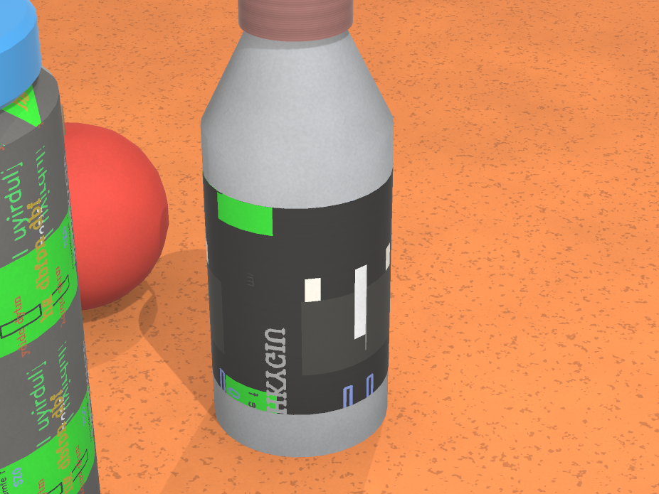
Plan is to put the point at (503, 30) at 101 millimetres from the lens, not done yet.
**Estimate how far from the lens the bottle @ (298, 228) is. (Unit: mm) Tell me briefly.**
The bottle @ (298, 228) is at a depth of 365 millimetres.

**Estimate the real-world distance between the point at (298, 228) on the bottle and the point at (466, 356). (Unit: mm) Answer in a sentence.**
From the point at (298, 228) on the bottle to the point at (466, 356) it is 105 millimetres.

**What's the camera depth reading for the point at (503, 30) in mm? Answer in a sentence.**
Seen from the camera, the point at (503, 30) lies at a depth of 709 millimetres.

